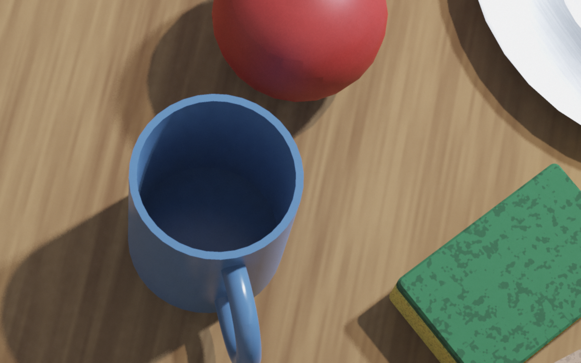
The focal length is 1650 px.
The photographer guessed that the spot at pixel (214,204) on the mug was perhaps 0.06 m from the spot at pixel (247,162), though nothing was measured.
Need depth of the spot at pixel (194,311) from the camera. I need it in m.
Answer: 0.7
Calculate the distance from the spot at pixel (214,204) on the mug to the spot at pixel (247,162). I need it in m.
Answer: 0.03
